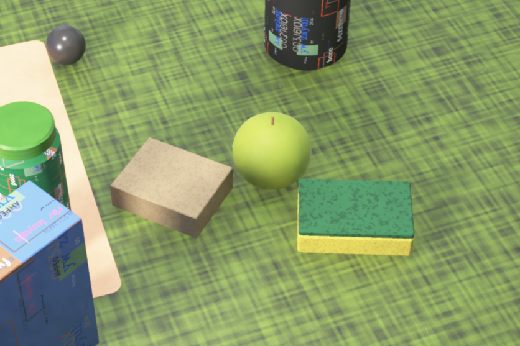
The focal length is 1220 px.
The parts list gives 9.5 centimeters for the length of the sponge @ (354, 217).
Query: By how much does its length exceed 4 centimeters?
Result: 5.5 centimeters
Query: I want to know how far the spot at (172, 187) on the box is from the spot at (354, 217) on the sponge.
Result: 15.7 centimeters
